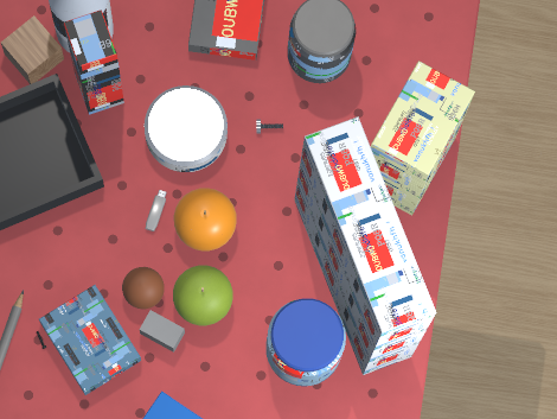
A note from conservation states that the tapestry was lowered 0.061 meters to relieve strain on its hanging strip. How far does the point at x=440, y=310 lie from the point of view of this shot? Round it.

3.2 meters

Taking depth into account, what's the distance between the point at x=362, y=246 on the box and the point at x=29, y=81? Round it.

0.5 meters

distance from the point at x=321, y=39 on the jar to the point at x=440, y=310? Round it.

1 meter

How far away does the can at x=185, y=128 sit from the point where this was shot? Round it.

2.4 meters

